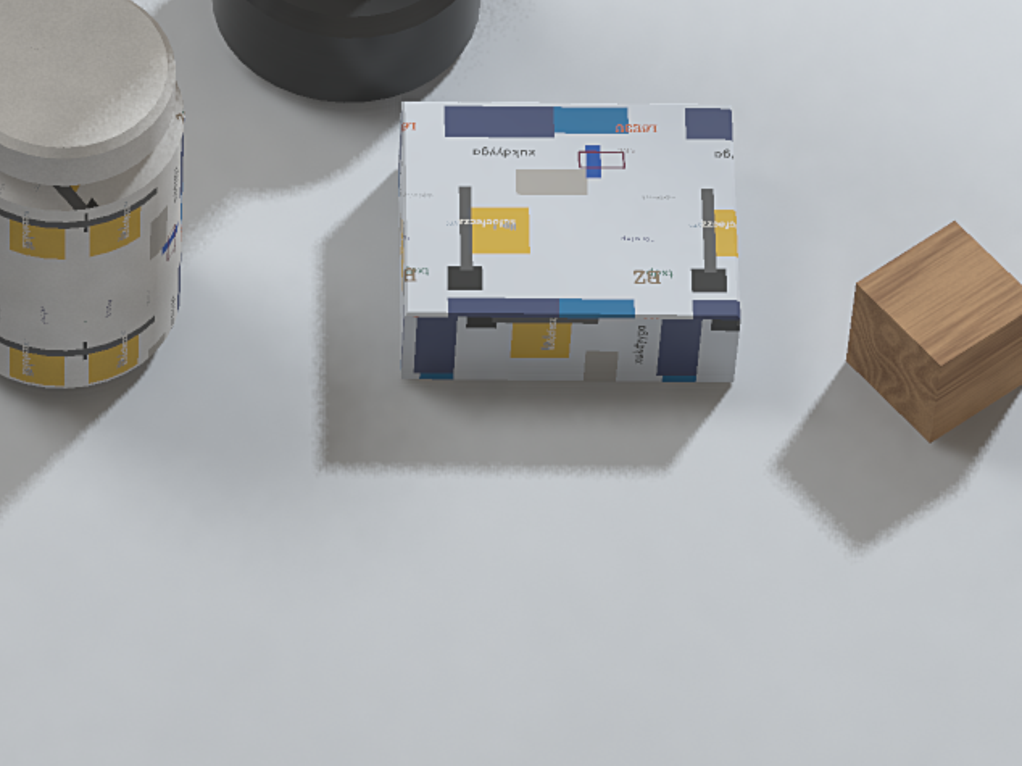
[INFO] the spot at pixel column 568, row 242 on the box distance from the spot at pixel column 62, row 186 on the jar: 0.14 metres.
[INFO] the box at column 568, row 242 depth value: 2.19 metres.
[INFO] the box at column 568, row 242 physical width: 0.09 metres.
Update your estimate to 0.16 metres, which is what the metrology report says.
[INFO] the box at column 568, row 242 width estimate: 0.16 metres.
